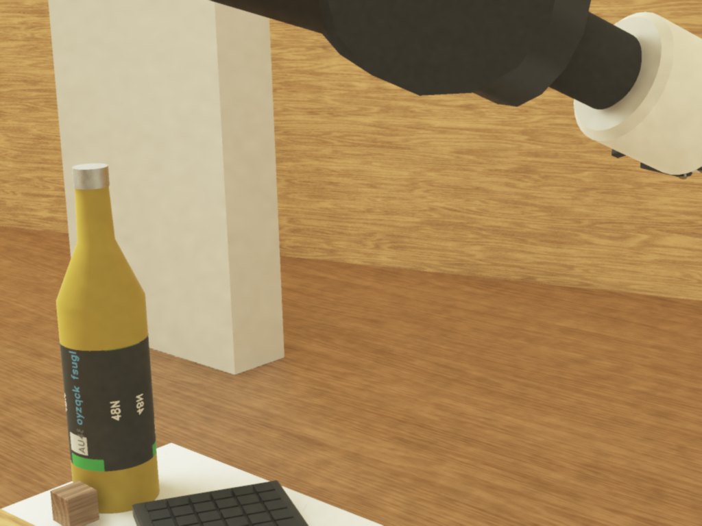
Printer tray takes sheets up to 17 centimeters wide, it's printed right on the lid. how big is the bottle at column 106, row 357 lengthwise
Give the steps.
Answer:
Depth ≈ 104.8 cm
Edges: (88, 164), (119, 512)
Size in pixels = √((119 − 88)² + (512 − 164)²) = 349 px
Focal length ≈ 1230 px
True size = depth × size in pixels ÷ focal length = 104.8 × 349 ÷ 1230 = 29.7 cm
